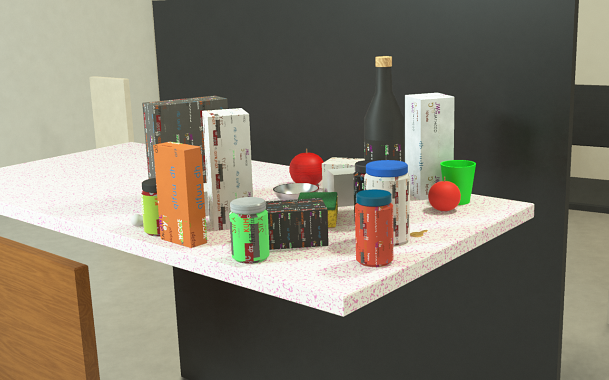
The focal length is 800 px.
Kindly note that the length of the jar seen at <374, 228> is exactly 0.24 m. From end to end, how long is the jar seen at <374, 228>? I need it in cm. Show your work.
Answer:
Actual size = 24.0 cm, as given
Answer: 24.0 cm
